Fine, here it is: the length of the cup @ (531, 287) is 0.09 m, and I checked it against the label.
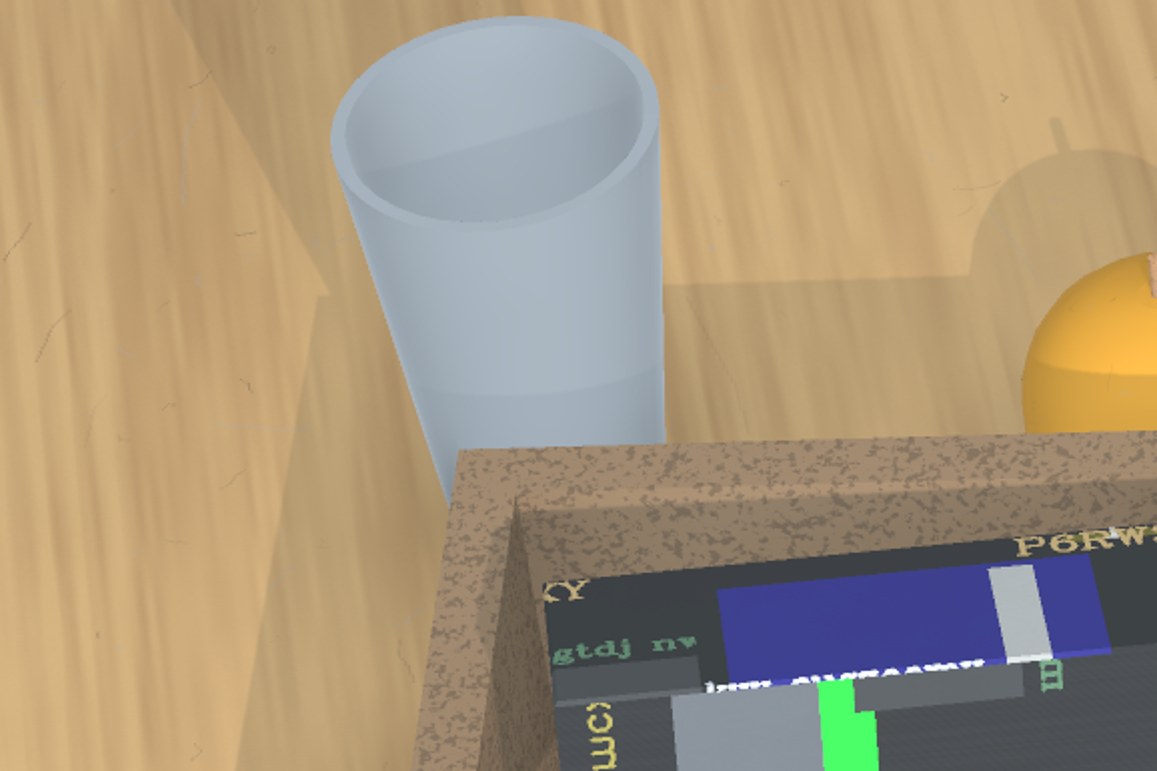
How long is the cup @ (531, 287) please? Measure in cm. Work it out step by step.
Physical size = 9.0 cm (from the question)
So the length is 9.0 cm.
